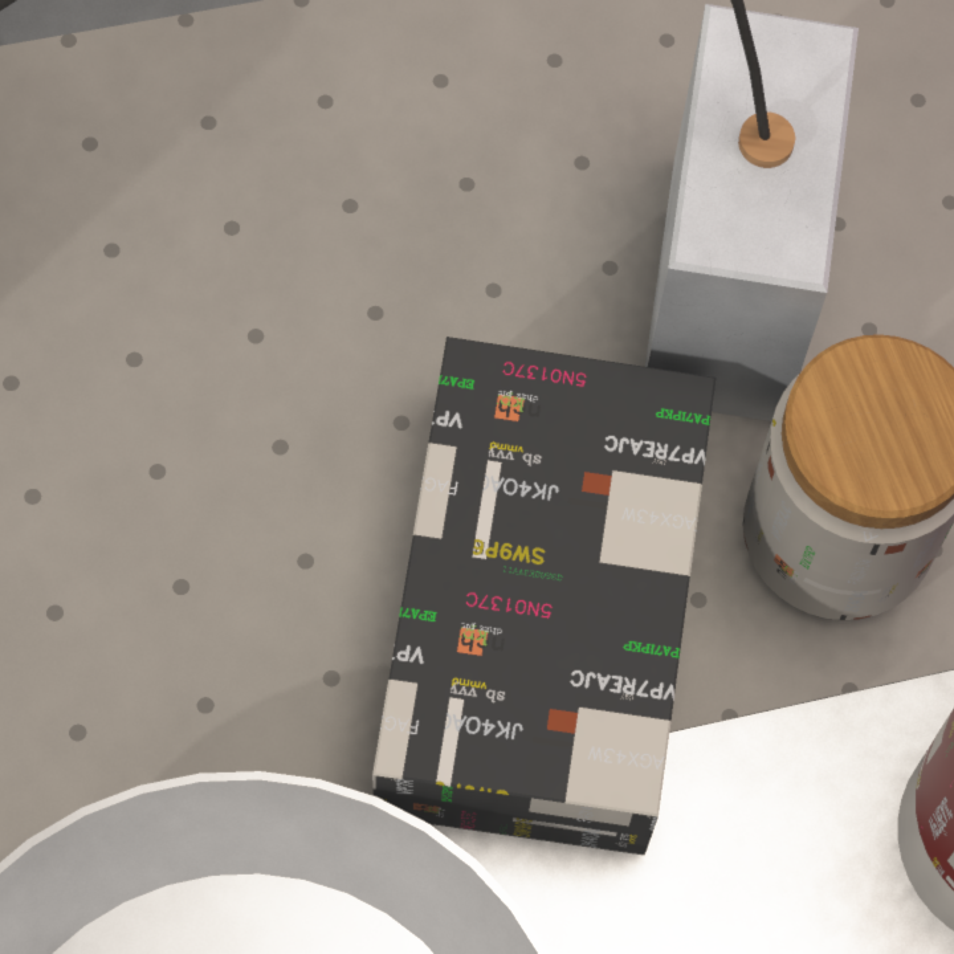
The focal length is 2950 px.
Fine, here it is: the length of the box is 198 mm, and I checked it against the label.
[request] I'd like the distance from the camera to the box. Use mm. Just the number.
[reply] 1183
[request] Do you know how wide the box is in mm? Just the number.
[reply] 113
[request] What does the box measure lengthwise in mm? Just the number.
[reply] 198
